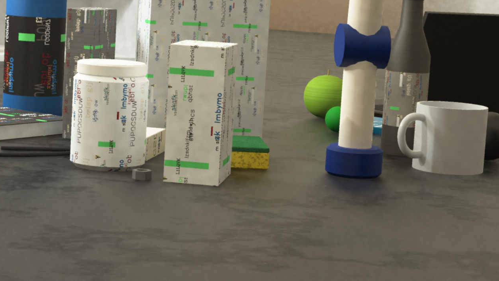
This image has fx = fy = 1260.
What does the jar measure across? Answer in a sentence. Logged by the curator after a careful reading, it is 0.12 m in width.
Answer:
In reality, the jar is 0.12 m wide.
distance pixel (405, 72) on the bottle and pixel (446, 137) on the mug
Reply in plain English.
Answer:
Straight-line distance, pixel (405, 72) on the bottle to pixel (446, 137) on the mug: 0.22 m.
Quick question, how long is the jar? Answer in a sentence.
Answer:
The longest visible dimension of the jar is 0.18 m.
